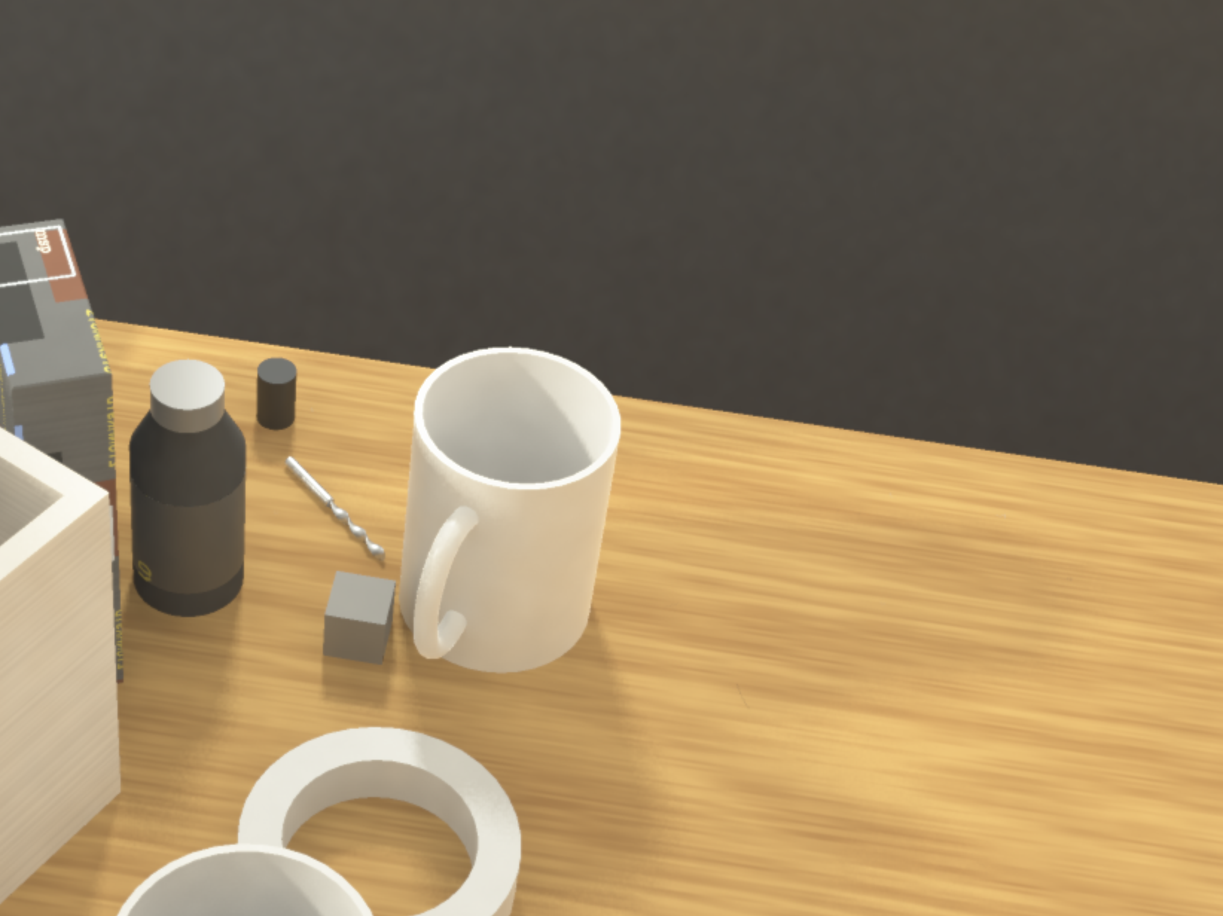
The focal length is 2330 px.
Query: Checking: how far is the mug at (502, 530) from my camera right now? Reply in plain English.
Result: The mug at (502, 530) sits about 936 mm away.
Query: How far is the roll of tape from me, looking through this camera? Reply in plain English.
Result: The camera is 931 mm from the roll of tape.
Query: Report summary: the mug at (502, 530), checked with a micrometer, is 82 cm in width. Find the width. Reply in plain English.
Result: Roughly 82 mm. The 82 cm figure must have the wrong number or unit.
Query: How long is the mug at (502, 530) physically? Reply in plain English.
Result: Roughly 137 mm at its longest.
